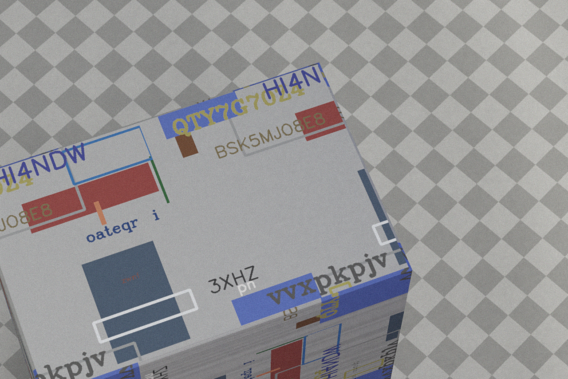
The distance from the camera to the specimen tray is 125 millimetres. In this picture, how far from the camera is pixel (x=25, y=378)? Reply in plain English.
Estimated at 614 millimetres.

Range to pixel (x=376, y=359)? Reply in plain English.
The camera is 505 millimetres from pixel (x=376, y=359).

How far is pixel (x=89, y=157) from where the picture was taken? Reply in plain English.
Roughly 465 millimetres from the viewpoint.

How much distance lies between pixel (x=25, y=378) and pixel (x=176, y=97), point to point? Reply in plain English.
It's about 118 millimetres.

